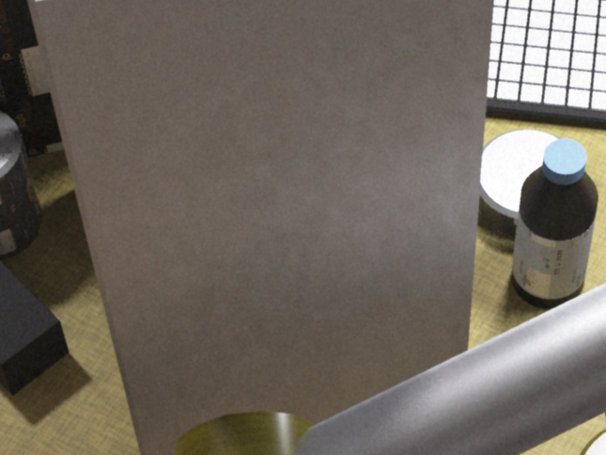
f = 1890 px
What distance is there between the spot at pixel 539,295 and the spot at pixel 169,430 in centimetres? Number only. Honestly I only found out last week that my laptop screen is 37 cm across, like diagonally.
32.1
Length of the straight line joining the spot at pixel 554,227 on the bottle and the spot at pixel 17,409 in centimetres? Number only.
41.6
